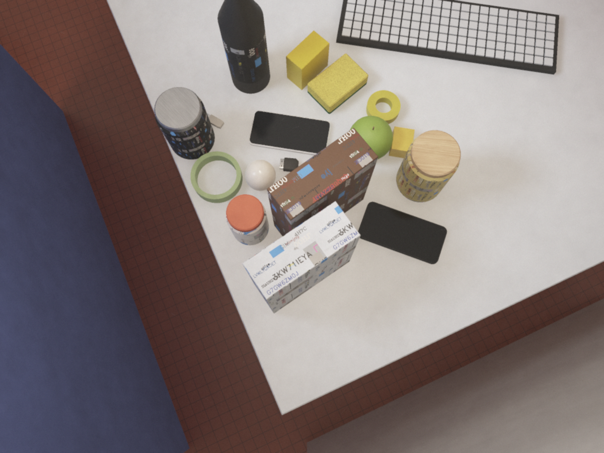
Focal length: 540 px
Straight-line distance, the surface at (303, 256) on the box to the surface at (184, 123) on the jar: 31.9 centimetres.
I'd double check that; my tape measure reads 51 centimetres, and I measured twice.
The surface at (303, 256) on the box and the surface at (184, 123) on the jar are 51 centimetres apart.
